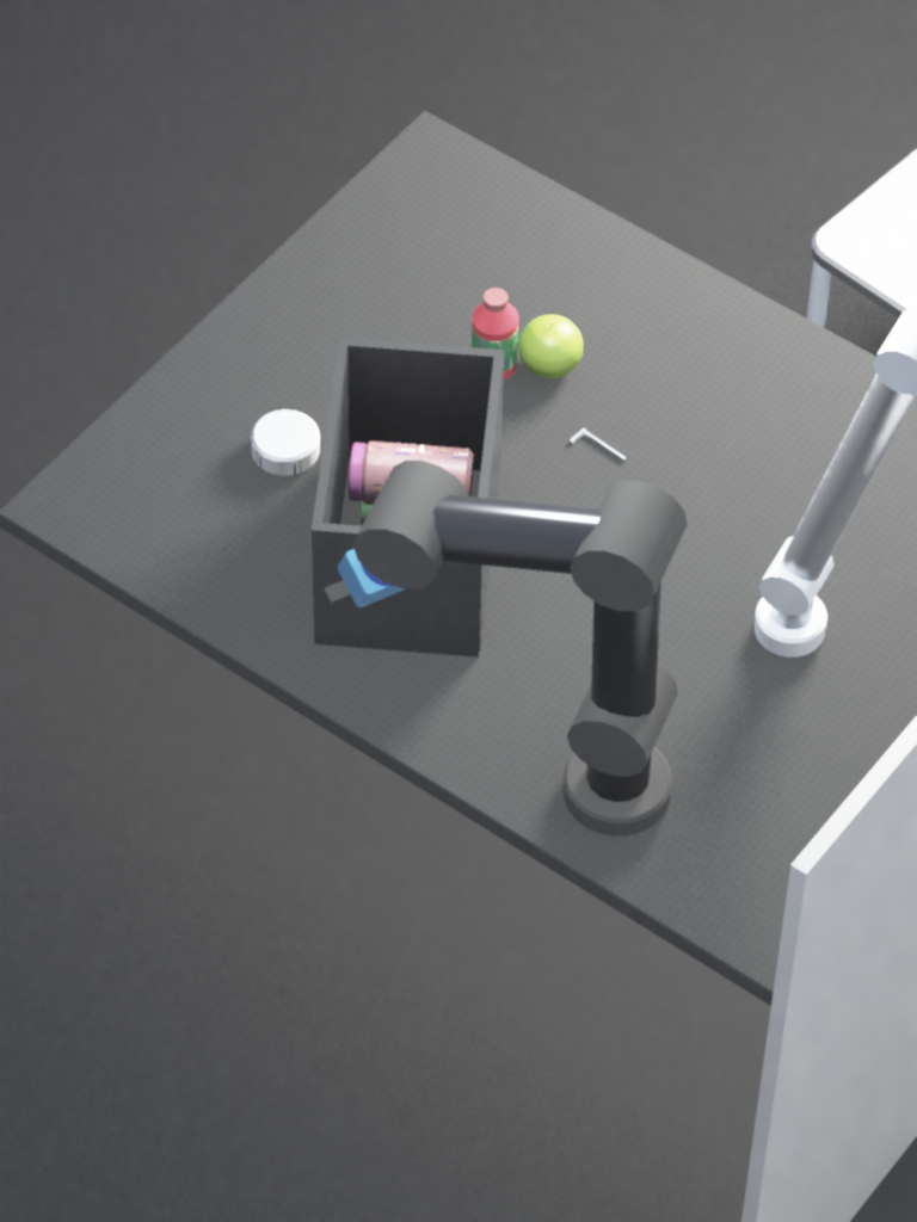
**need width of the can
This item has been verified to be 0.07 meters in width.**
0.07 meters

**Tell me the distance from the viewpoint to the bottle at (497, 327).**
The camera is 4.18 meters from the bottle at (497, 327).

